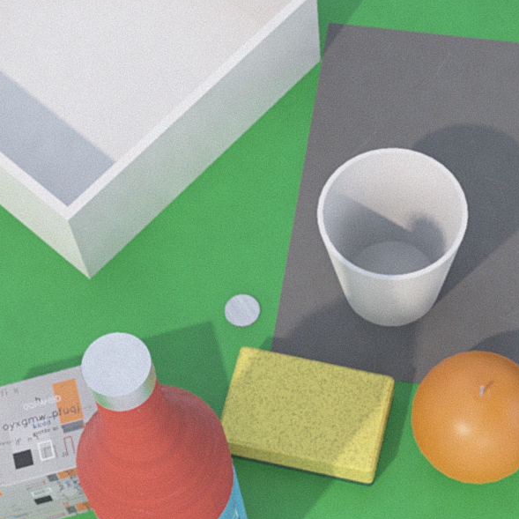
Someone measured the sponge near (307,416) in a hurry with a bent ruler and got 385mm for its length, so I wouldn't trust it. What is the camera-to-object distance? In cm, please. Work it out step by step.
Actual size: about 10.0 cm
Endpoints: (226, 398), (384, 432)
Size in pixels = sqrt((384 - 226)^2 + (432 - 398)^2) = 162 px
Focal length: about 1530 px
Depth = focal length * actual size / size in pixels = 1530 * 10.0 / 162 = 94.4 cm
